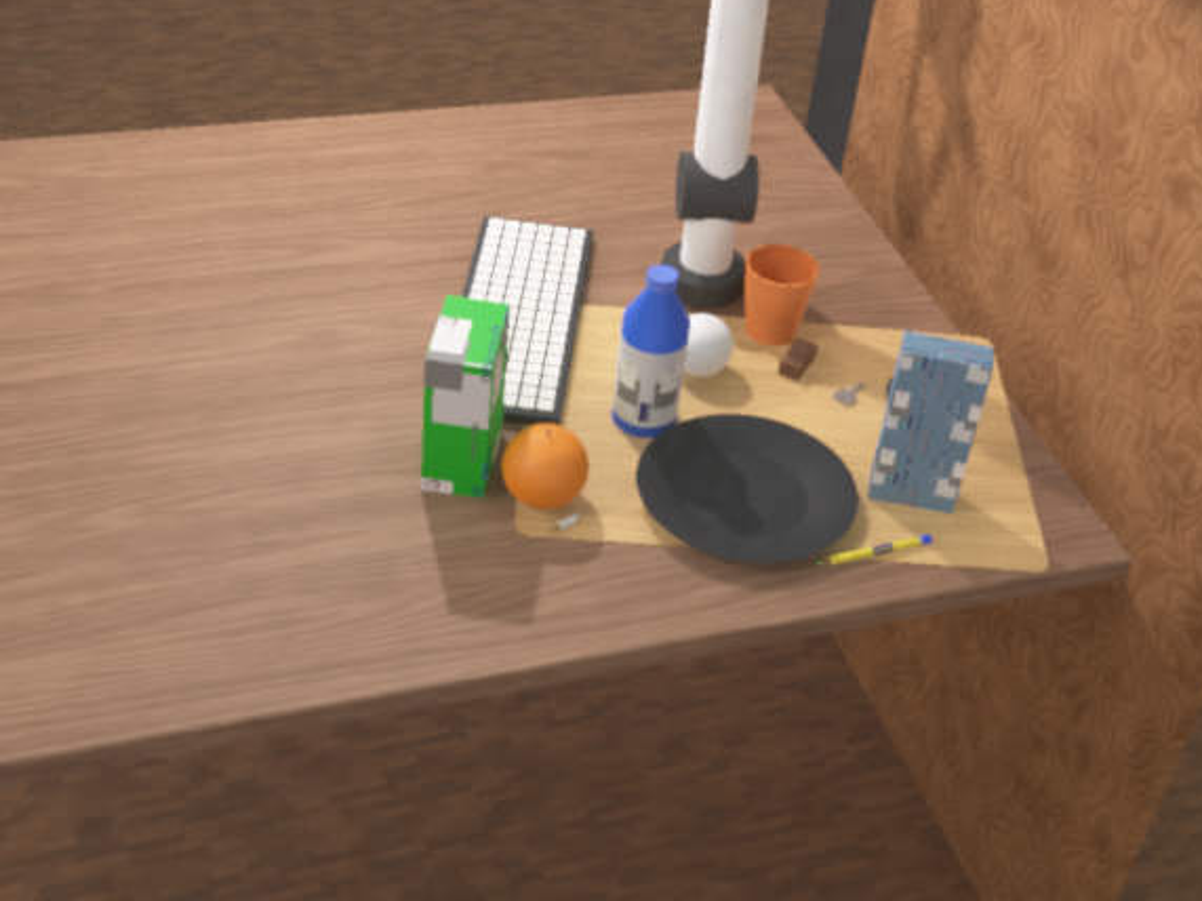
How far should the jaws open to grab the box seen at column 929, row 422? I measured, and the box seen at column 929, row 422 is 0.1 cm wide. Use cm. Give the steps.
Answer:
0.1 cm can't be right, so I'll go by the picture.
Depth ~ 171.8 cm
Endpoints: (885, 411), (973, 432)
Size in the image = sqrt((973 - 885)**2 + (432 - 411)**2) = 90 px
Focal length ~ 1780 px
Actual size = depth * size in the image / focal length = 171.8 * 90 / 1780 = 8.7 cm
